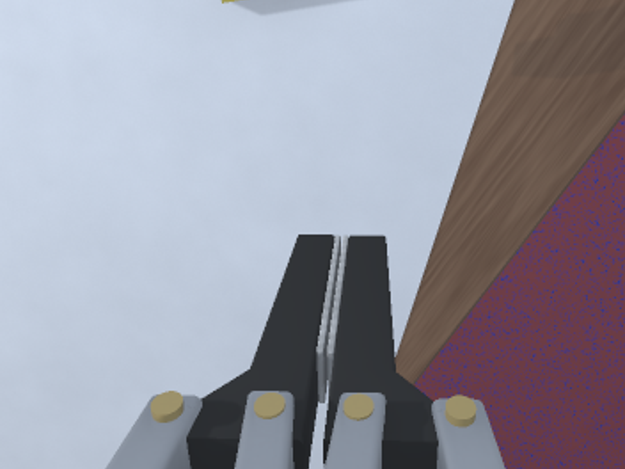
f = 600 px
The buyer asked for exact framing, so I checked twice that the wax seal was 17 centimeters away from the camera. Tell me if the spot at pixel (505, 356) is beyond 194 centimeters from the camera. no
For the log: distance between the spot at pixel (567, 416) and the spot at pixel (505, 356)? approximately 22.1 centimeters
